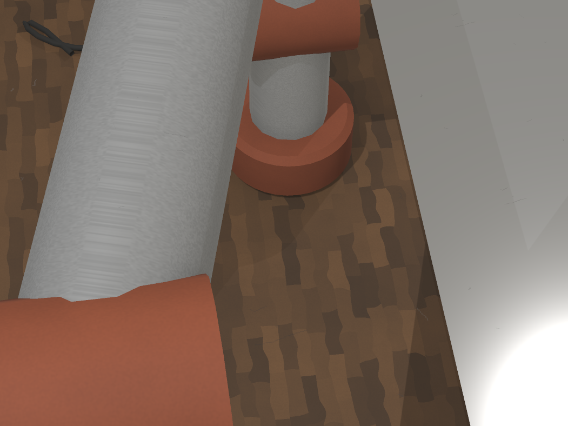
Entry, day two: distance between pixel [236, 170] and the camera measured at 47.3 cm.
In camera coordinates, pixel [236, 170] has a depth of 47.3 cm.
